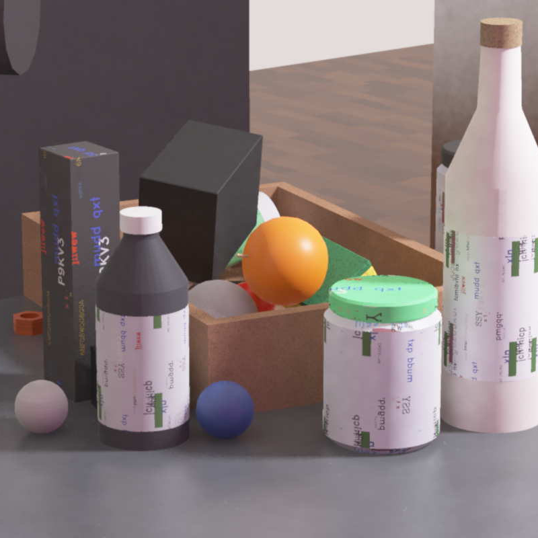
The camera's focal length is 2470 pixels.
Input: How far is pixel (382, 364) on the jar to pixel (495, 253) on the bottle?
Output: 0.12m.
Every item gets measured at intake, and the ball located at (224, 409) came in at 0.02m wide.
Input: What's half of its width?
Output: 0.01m.
